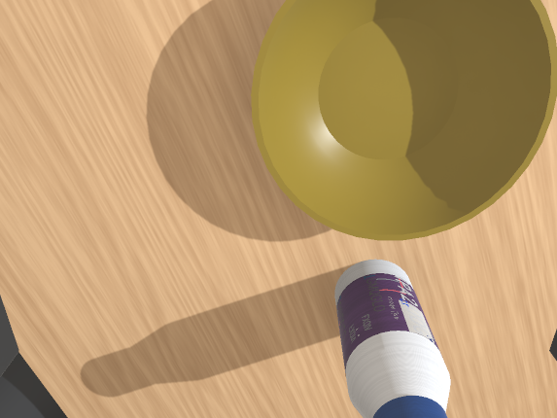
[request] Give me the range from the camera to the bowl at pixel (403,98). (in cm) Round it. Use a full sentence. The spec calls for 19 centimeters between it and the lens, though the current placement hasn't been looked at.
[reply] The range from the camera to the bowl at pixel (403,98) is 22 centimeters.
